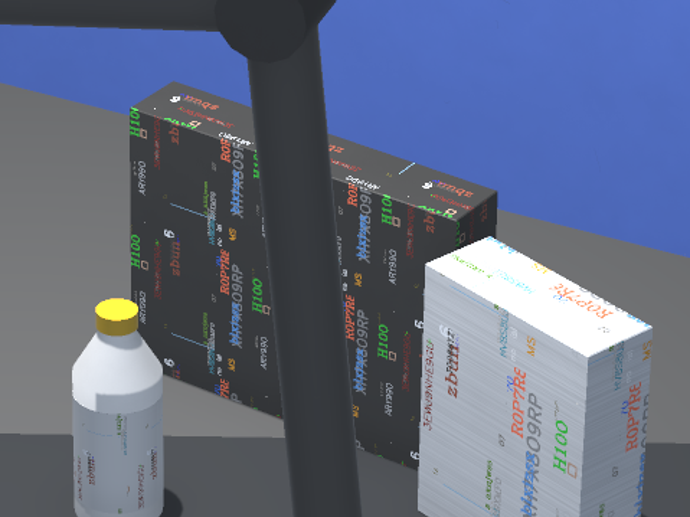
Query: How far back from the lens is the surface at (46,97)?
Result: It's 3.54 metres away.
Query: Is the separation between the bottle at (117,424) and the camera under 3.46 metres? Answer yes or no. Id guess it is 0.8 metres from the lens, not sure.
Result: Yes
